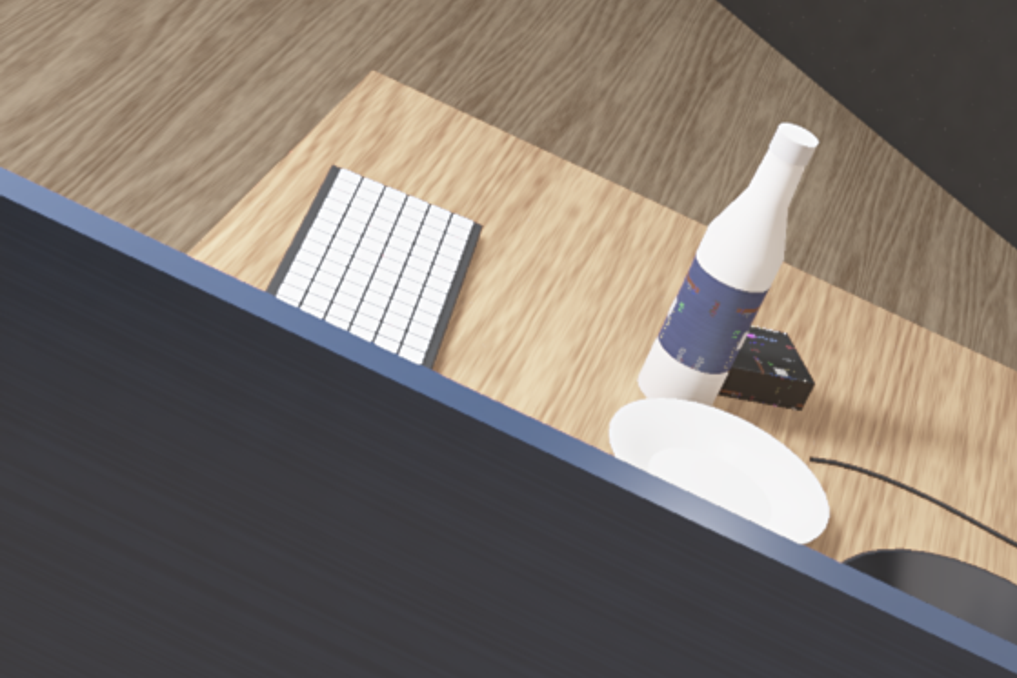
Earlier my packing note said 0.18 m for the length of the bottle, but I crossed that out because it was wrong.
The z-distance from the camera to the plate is 1.66 m.
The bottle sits 1.65 m from the camera.
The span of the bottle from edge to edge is 0.06 m.
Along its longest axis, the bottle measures 0.23 m.
